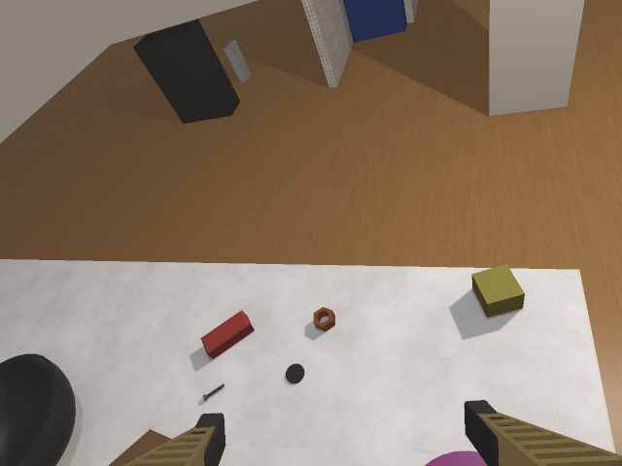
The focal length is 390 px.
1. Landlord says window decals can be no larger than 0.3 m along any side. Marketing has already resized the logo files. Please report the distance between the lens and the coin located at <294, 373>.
Close to 0.355 m.
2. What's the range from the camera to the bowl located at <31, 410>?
Depth: 0.419 m.
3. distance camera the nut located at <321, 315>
The depth is 0.383 m.
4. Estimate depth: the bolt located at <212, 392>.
That's 0.368 m.
